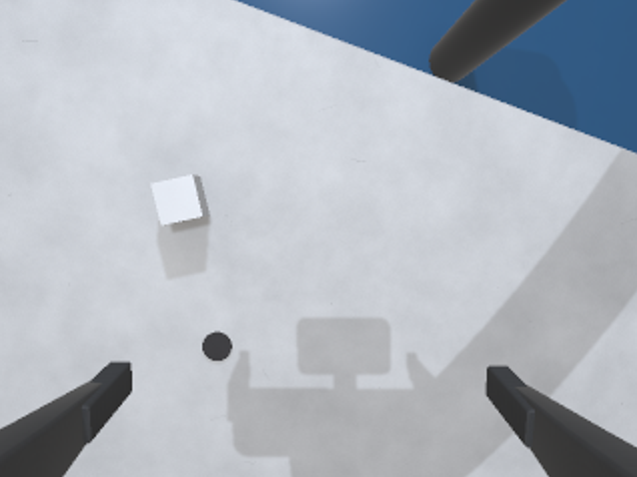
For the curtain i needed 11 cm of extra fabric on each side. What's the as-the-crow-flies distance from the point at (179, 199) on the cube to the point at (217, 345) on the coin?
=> Around 11.9 cm
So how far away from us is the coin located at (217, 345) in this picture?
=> Around 40.3 cm
